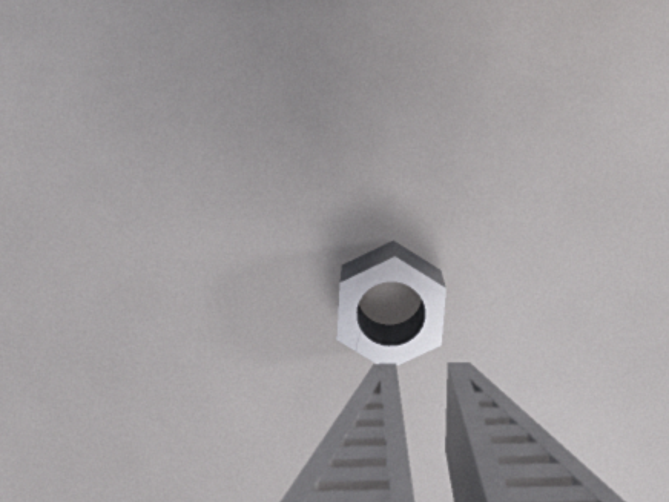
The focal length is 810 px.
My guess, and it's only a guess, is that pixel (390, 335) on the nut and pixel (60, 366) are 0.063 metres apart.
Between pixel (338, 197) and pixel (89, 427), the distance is 0.07 metres.
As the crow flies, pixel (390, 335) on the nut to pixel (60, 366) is 0.066 metres.
